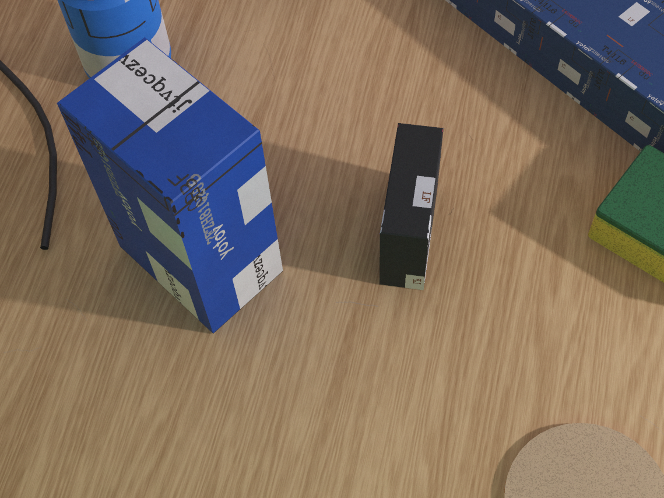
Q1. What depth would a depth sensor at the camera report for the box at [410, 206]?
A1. 61.8 centimeters

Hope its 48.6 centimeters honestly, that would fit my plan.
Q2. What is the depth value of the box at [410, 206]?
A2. 61.8 centimeters

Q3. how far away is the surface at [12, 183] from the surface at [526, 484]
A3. 40 centimeters

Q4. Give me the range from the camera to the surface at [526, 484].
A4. 59.8 centimeters

